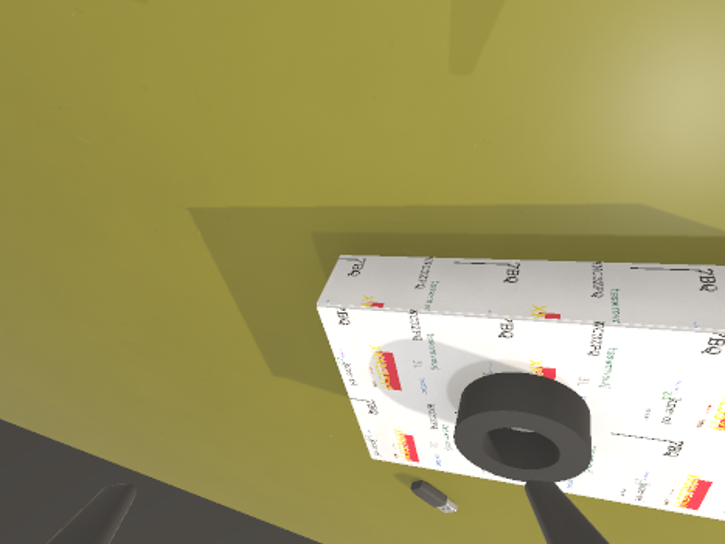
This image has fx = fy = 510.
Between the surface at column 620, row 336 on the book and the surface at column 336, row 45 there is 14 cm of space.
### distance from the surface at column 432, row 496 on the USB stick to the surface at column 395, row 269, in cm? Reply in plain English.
The direct distance between the surface at column 432, row 496 on the USB stick and the surface at column 395, row 269 works out to 21.9 cm.

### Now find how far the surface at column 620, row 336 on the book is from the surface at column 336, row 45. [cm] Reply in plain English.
Measured in 3D, the distance from the surface at column 620, row 336 on the book to the surface at column 336, row 45 is 14 cm.

